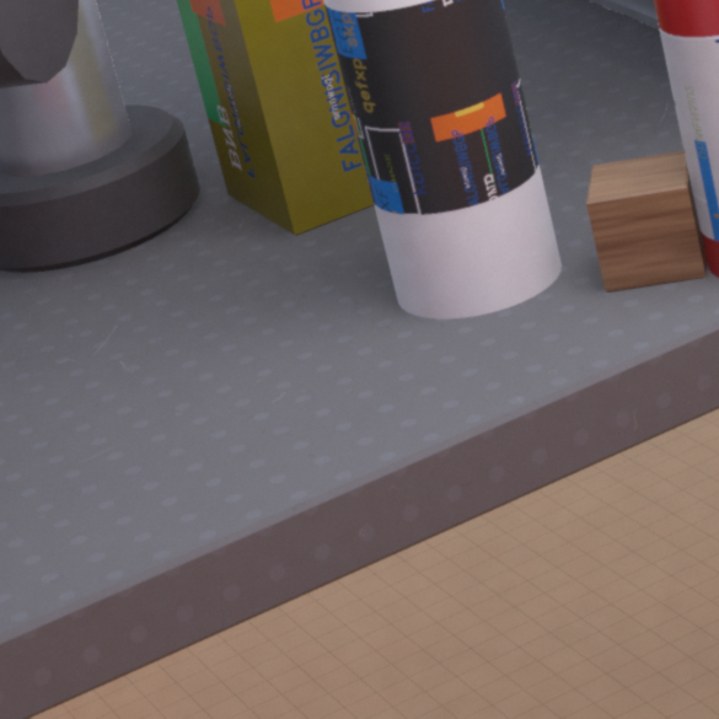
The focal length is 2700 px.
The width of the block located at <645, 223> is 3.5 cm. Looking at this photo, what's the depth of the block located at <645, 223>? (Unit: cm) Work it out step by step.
Real span ≈ 3.5 cm, as given
Opposite edges: (593, 232), (695, 212)
Span in the image = sqrt((695 - 593)^2 + (232 - 212)^2) = 104 px
Distance from the camera = focal length * real span / span in the image = 2700 * 3.5 / 104 = 90.9 cm
